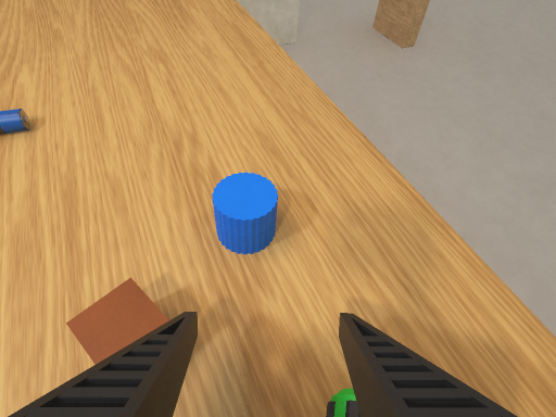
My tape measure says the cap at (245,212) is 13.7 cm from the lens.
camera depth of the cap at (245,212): 13.7 cm.
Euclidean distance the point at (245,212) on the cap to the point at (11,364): 9.6 cm.
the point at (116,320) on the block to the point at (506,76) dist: 203.9 cm.
